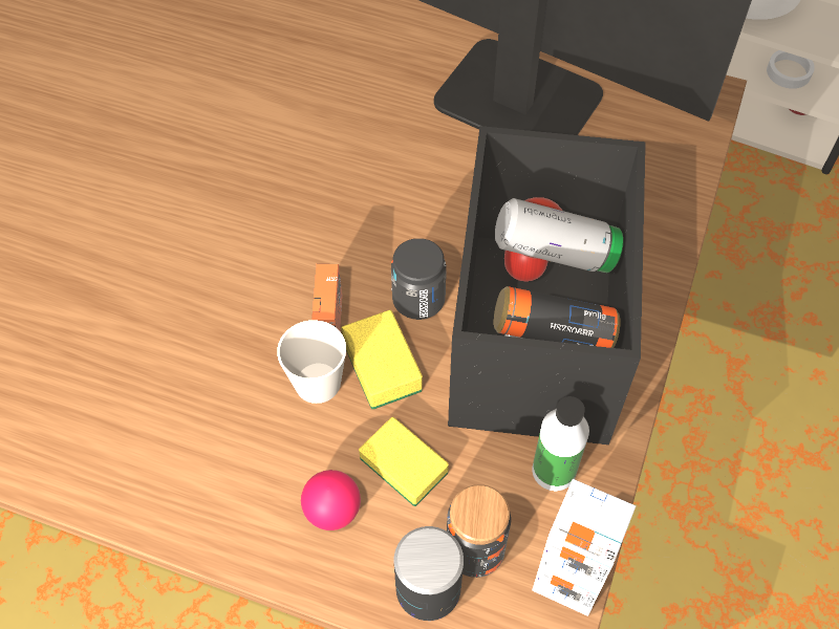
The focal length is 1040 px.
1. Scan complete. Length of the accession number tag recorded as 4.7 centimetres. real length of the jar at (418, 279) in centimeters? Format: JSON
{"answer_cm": 10.9}
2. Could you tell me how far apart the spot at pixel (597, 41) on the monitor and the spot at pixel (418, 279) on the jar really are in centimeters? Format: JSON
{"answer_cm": 41.7}
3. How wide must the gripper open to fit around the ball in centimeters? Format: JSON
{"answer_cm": 6.7}
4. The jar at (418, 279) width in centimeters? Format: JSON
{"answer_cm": 6.8}
